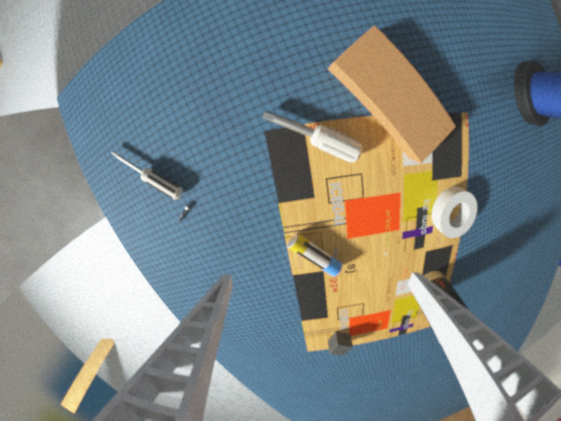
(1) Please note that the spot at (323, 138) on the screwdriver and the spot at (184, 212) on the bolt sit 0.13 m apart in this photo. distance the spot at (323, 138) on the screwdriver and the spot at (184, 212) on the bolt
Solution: 0.13 m
